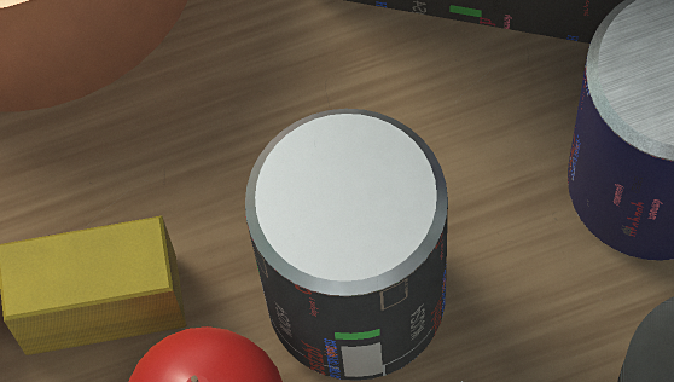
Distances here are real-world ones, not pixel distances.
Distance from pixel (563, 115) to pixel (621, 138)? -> roughly 4.8 inches
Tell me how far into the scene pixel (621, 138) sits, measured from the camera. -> roughly 27.1 inches
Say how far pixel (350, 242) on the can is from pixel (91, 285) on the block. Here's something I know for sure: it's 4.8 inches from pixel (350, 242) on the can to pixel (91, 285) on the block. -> 4.8 inches
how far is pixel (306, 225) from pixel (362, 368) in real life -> roughly 3.7 inches
